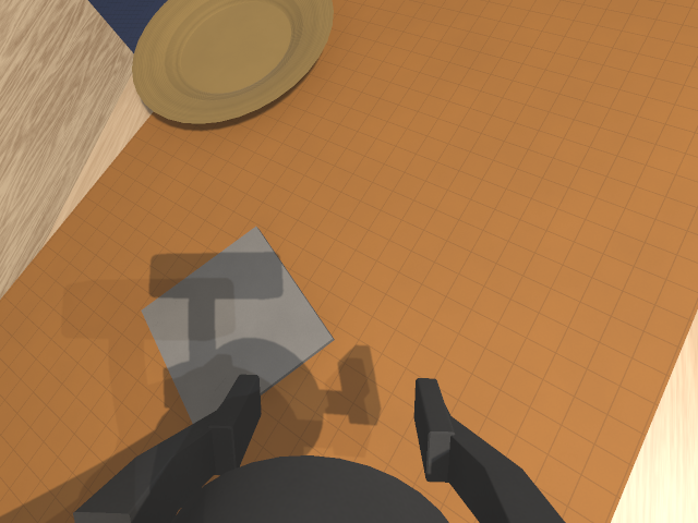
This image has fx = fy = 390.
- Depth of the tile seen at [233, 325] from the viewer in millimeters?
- 239 mm
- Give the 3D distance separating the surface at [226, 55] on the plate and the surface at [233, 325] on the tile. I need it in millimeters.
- 231 mm
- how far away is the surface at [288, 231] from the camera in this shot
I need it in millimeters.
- 259 mm
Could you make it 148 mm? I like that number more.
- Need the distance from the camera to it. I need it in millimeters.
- 259 mm
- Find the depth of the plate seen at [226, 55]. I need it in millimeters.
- 325 mm
